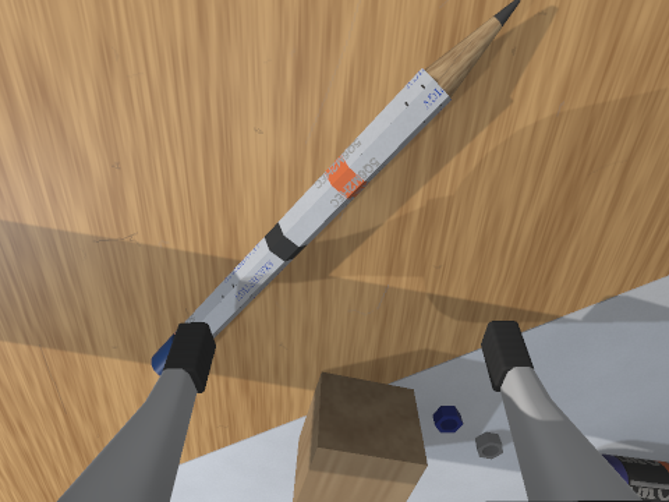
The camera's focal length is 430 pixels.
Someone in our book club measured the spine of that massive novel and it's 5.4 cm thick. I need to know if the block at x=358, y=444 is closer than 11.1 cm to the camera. No
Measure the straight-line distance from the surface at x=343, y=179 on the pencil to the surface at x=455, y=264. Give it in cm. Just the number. 4.9
